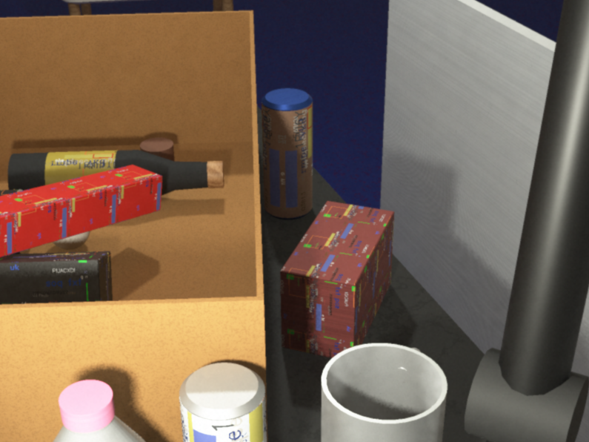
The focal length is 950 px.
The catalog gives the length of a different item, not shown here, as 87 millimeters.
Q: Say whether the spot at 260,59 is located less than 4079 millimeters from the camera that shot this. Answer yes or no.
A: yes
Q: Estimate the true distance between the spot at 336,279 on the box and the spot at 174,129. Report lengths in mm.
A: 472 millimeters
